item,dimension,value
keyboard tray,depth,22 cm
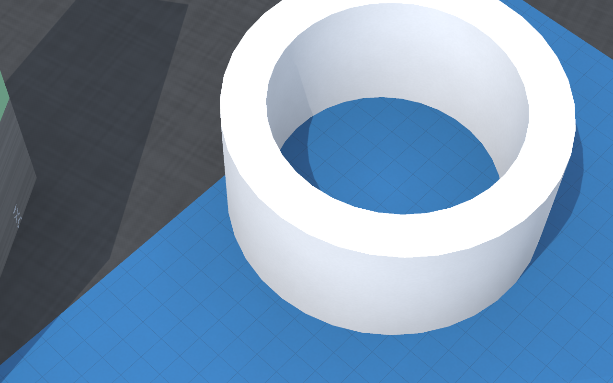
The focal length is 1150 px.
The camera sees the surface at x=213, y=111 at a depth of 38.9 cm.
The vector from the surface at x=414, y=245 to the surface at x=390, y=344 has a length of 4.9 cm.
